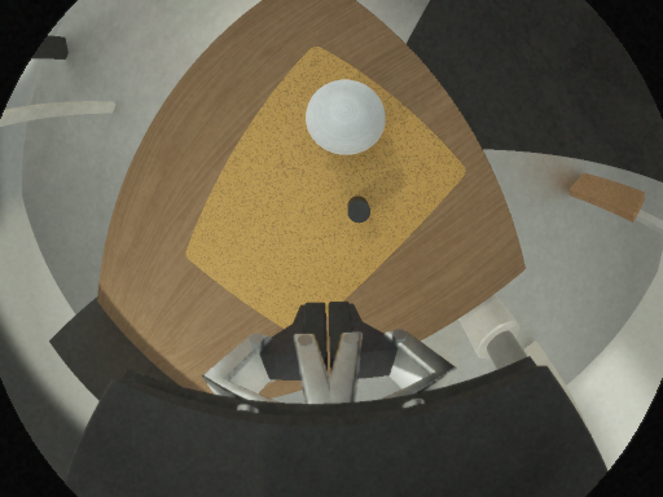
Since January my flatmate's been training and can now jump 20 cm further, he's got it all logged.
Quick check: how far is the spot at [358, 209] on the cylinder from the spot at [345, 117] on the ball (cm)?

9

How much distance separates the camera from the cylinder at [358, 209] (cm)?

20

